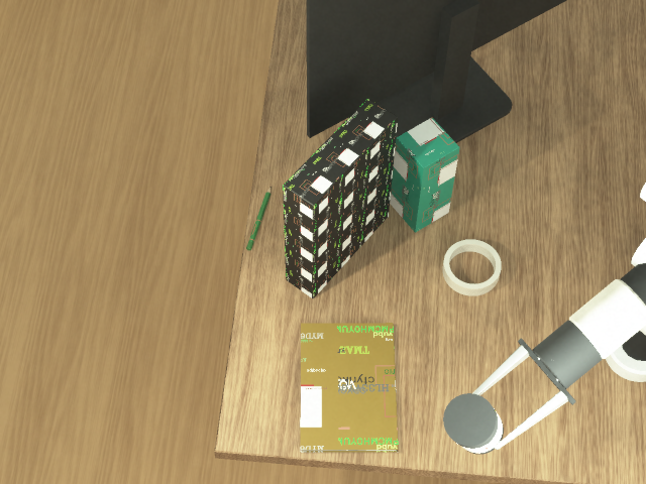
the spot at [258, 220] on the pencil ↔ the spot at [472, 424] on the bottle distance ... 0.78m
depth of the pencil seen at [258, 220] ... 2.15m
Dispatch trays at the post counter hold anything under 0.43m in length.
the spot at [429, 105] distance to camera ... 2.28m
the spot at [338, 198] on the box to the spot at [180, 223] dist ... 1.26m
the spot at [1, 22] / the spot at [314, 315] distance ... 1.76m
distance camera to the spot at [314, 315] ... 2.07m
